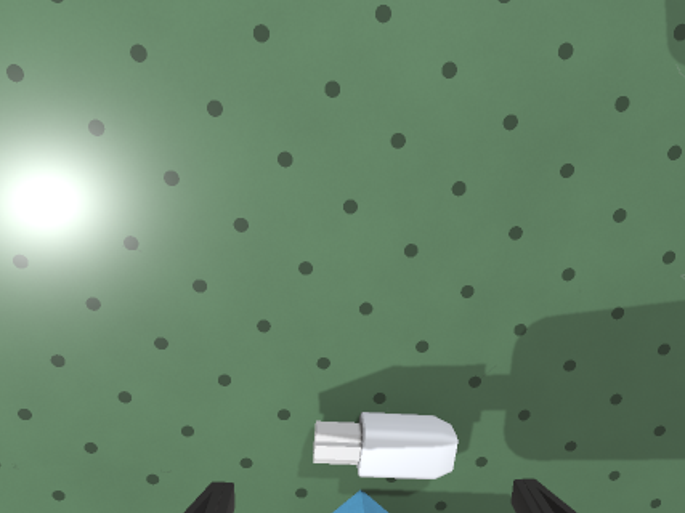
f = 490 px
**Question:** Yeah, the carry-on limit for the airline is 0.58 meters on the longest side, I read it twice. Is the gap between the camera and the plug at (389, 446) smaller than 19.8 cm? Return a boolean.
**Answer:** true

